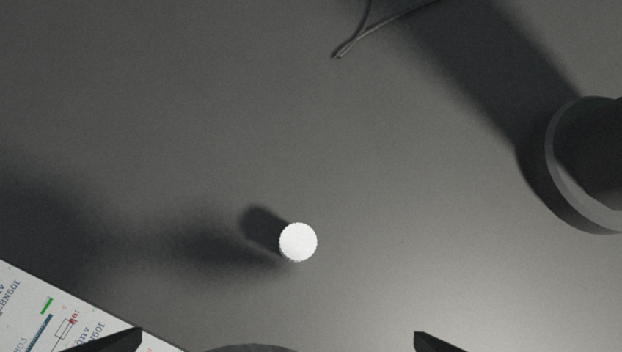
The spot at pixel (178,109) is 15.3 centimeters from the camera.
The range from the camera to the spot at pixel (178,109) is 15.3 centimeters.
